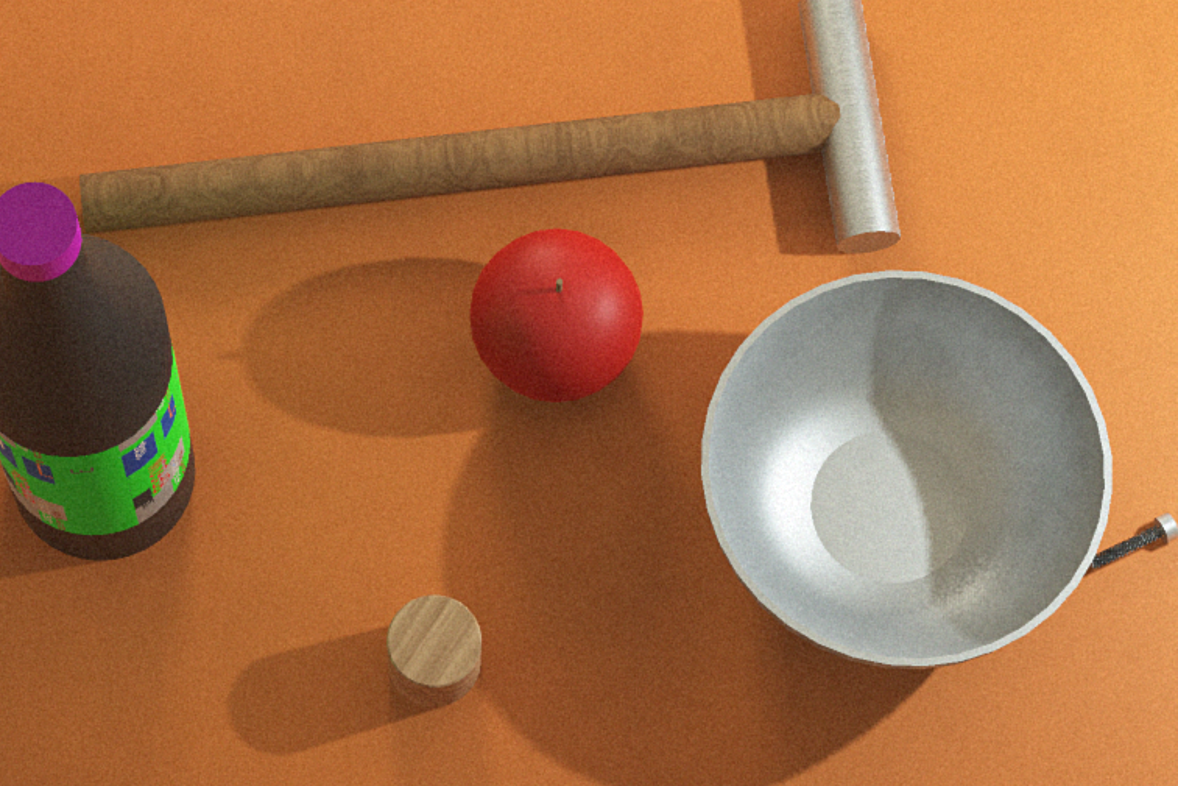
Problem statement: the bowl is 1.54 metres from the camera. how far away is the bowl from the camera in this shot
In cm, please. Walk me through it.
Depth = 154.0 cm (given)
No estimate is needed, so the answer is 154.0 cm.
